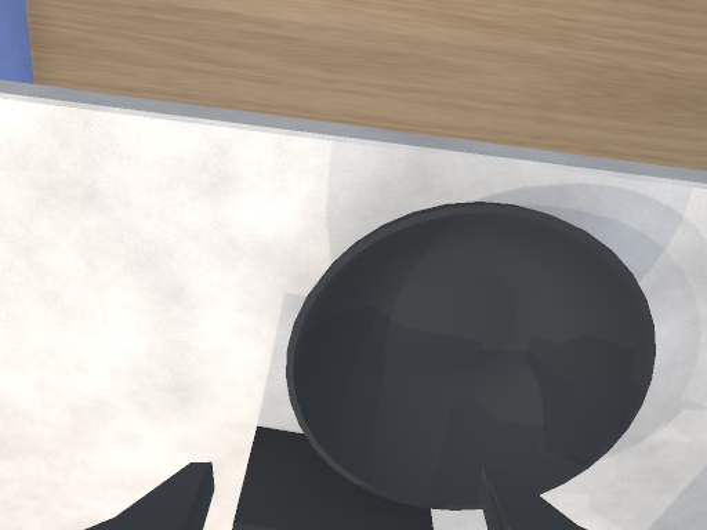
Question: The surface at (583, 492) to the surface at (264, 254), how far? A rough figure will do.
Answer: Around 9 inches.

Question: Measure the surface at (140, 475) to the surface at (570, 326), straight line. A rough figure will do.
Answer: Around 10 inches.

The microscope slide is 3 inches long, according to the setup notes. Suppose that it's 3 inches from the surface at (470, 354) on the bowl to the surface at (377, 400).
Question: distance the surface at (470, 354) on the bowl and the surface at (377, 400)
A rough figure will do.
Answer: 3 inches.

